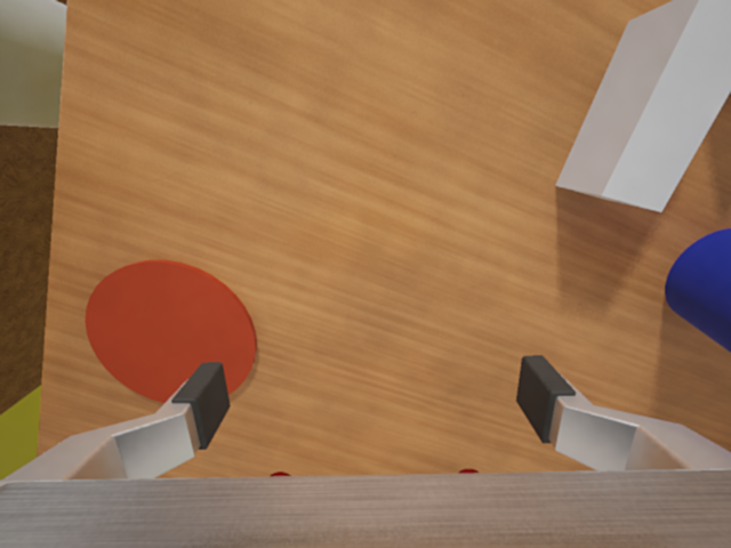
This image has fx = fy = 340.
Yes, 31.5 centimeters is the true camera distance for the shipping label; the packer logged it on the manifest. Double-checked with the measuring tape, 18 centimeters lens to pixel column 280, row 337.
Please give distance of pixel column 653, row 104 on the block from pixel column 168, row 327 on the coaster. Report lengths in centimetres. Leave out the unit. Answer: 22.3
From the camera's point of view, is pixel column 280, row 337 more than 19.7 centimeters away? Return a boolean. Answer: False
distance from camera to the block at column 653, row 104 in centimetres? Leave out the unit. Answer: 11.2
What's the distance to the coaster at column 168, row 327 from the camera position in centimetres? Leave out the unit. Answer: 17.4
